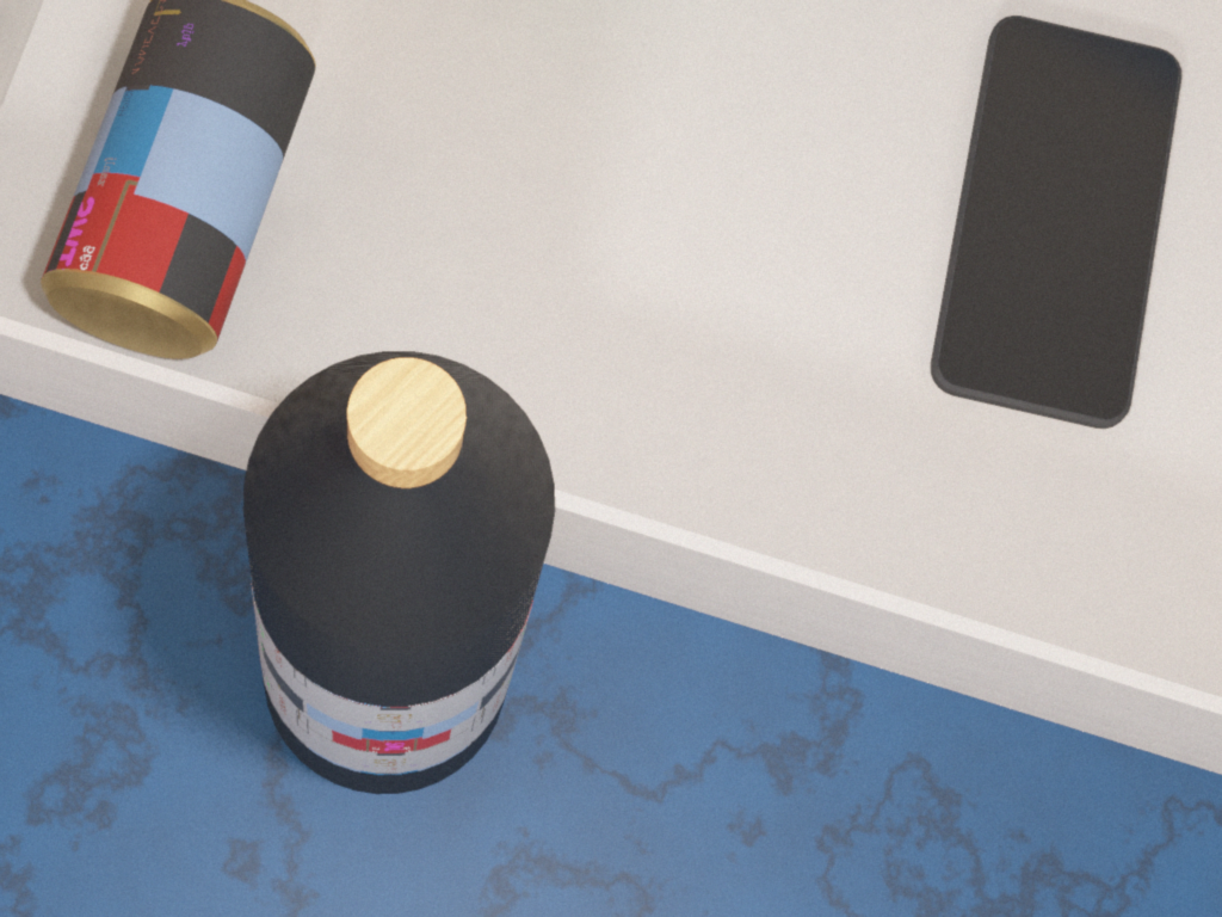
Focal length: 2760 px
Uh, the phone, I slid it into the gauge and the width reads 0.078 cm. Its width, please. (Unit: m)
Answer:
0.078 cm can't be right. It looks like about 0.078 m.
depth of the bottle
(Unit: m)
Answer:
About 0.739 m.
